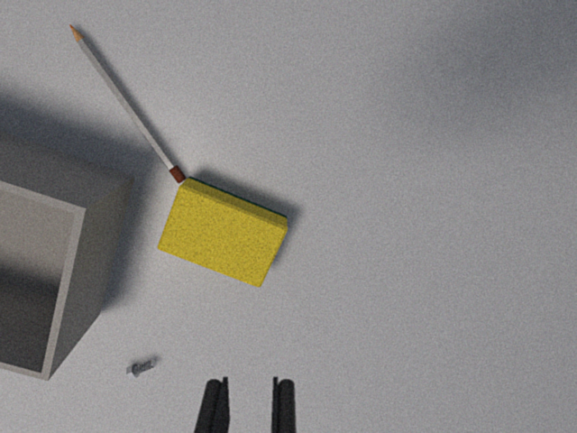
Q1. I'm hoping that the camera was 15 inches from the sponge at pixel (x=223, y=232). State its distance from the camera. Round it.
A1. ~12 inches.

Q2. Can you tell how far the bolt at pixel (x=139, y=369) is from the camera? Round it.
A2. ~15 inches.

